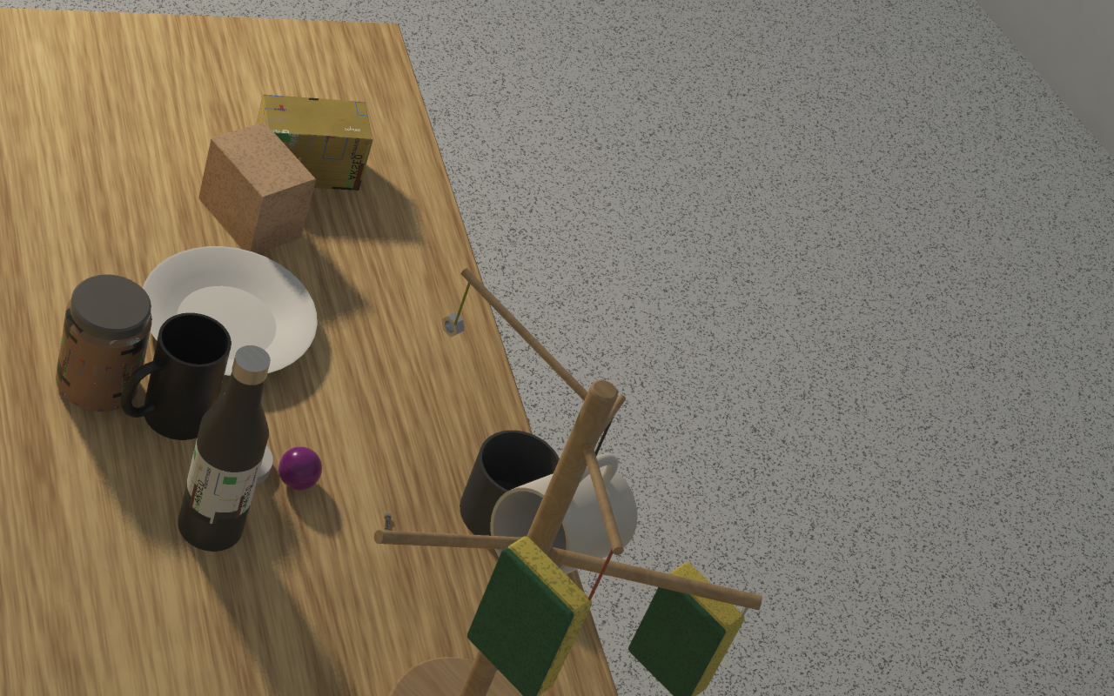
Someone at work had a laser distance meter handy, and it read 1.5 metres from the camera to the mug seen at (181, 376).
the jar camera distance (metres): 1.49
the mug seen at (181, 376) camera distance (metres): 1.5
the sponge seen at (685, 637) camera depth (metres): 1.33
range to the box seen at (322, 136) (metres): 1.72
